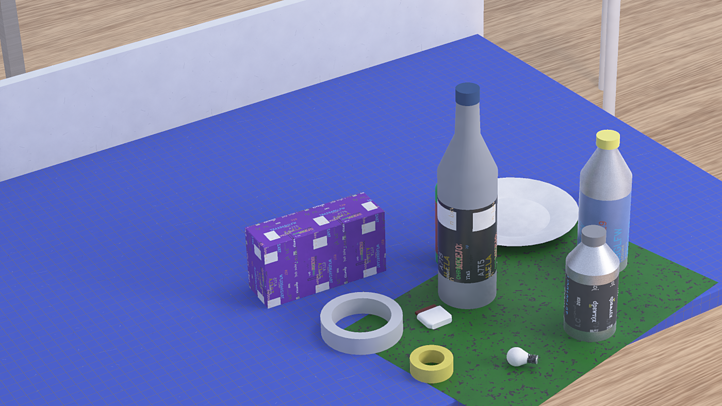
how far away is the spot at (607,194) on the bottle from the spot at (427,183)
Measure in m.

around 0.36 m

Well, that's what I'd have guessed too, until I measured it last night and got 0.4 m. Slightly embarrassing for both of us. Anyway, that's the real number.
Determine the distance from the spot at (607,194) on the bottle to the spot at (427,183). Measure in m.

0.4 m

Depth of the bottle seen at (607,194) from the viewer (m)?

around 2.48 m

